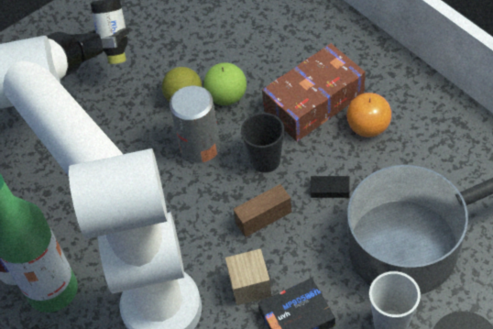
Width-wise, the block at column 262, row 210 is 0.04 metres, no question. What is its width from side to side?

Based on your figure, 0.04 metres.

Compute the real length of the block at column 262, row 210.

It's 0.08 metres long.

